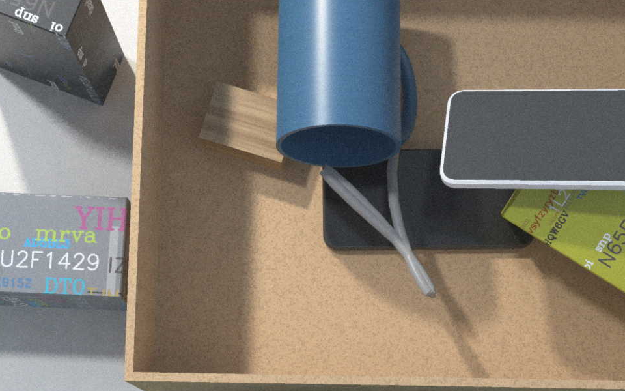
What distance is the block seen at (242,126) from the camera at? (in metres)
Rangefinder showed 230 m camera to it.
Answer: That 230 m doesn't fit this picture. I'd estimate 0.963 m.
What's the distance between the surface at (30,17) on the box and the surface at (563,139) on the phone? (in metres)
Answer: I'd say 0.325 m.
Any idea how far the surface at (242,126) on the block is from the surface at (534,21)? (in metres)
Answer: Looks like 0.217 m.
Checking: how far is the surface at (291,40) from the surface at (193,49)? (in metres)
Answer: Just about 0.112 m.
